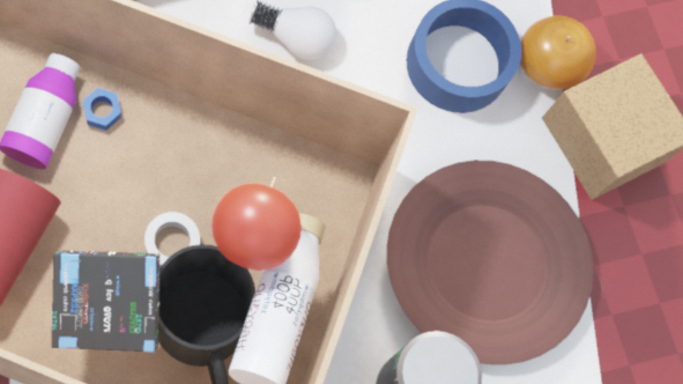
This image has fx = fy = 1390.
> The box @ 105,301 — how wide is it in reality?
0.084 metres wide.
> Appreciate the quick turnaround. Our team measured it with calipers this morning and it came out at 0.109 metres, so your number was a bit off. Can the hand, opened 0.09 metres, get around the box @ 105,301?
no
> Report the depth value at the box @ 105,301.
The depth is 1.415 metres.
